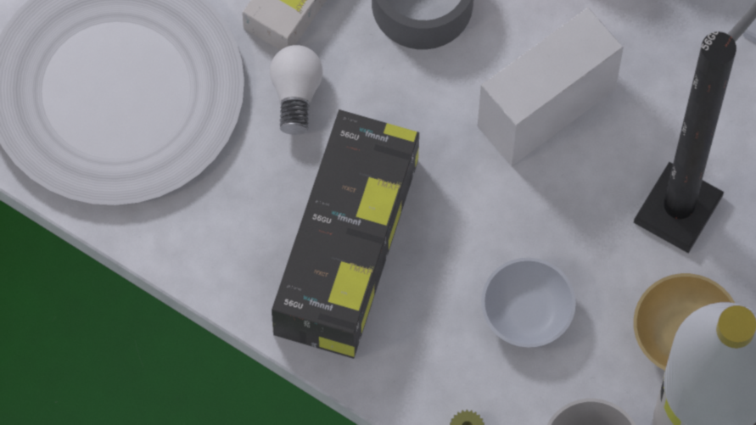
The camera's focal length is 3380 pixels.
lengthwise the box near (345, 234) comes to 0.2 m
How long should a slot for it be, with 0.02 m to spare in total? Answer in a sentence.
That comes to 0.22 m.
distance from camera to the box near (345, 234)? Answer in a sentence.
The camera is 2.84 m from the box near (345, 234).
